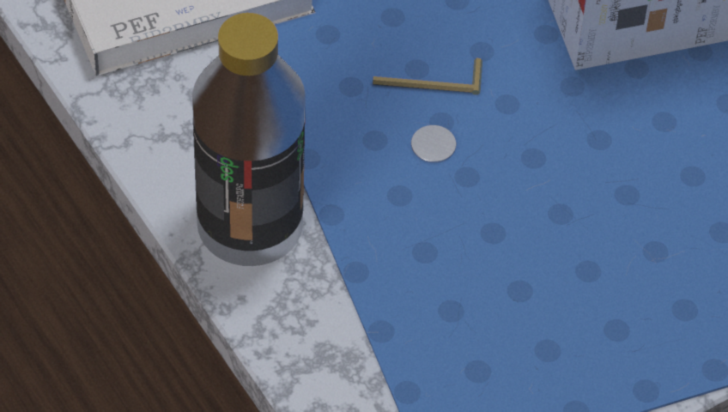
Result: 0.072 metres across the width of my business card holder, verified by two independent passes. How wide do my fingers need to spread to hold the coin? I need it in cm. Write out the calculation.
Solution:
Depth ≈ 150.4 cm
Edges: (411, 144), (455, 144)
Apparent size = 455 − 411 = 44 px
Focal length ≈ 2690 px
Physical size = depth × apparent size ÷ focal length = 150.4 × 44 ÷ 2690 = 2.5 cm
